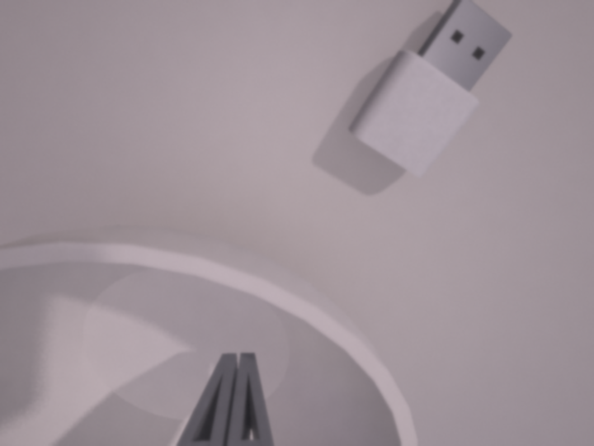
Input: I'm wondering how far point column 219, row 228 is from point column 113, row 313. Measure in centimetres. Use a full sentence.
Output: A string stretched from point column 113, row 313 to point column 219, row 228 would measure 3.7 cm.
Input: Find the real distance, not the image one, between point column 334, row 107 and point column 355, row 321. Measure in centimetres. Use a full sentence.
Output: A straight line from point column 334, row 107 to point column 355, row 321 would be 5.9 cm long.
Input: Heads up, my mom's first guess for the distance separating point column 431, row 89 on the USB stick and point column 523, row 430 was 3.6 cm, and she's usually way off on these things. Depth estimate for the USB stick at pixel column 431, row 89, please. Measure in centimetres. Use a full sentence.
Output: Seen from the camera, the USB stick at pixel column 431, row 89 lies at a depth of 7 cm.
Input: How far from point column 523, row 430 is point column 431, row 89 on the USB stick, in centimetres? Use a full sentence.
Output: As the crow flies, point column 431, row 89 on the USB stick to point column 523, row 430 is 12.2 cm.
